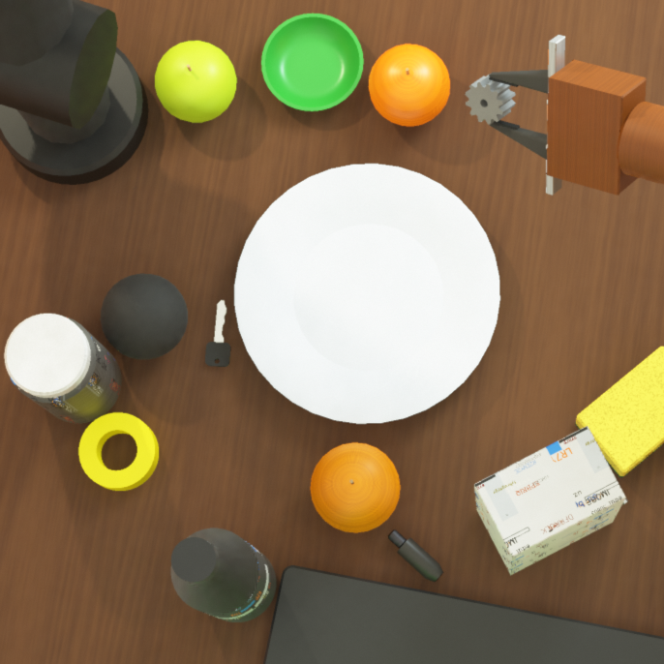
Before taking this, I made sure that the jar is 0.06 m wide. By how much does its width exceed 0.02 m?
0.04 m.

